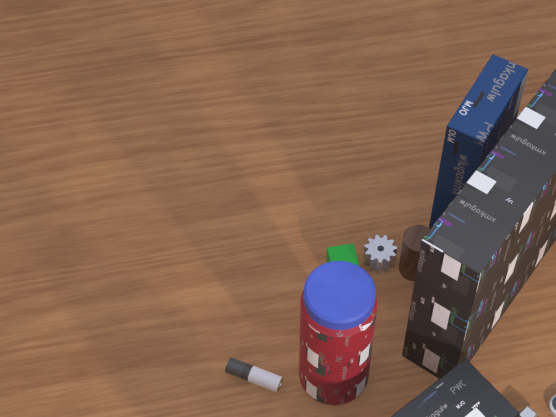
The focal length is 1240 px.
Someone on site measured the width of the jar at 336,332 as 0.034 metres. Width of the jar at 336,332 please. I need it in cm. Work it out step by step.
Physical span = 3.4 cm, as given
So the width is 3.4 cm.
